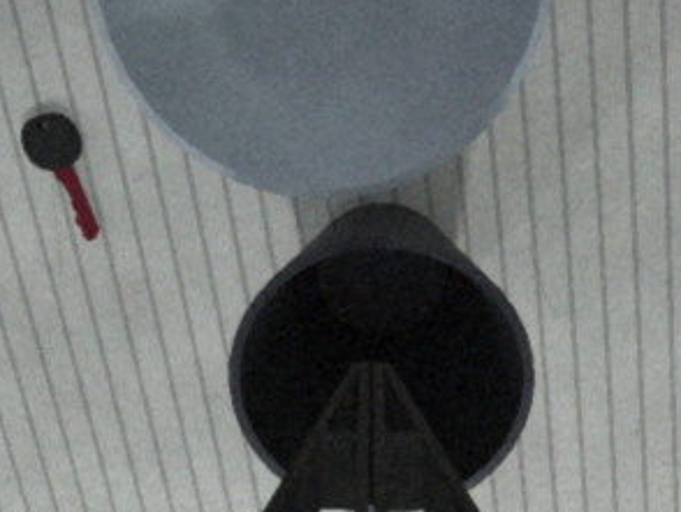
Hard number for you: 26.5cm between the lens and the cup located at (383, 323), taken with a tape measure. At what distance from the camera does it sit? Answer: 26.5cm
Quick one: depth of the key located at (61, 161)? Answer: 25.4cm
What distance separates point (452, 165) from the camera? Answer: 24.7cm
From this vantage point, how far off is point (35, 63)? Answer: 24.6cm
